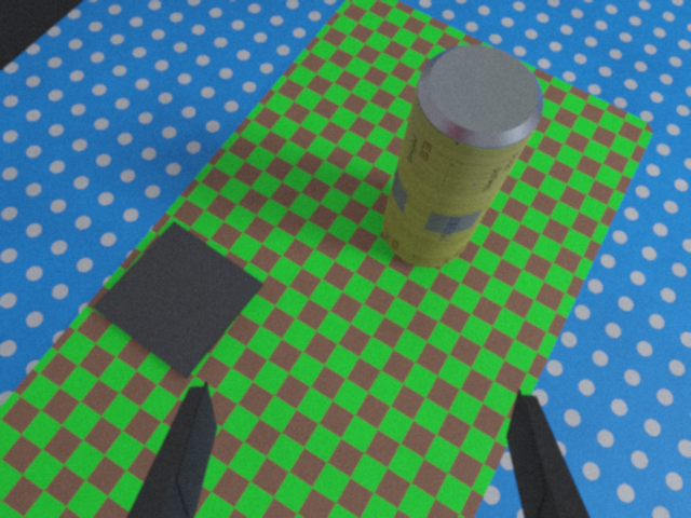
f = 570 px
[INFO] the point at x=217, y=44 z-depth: 40.8 cm.
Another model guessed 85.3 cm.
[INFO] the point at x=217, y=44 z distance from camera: 40.8 cm.
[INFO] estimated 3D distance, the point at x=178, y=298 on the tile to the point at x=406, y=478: 16 cm.
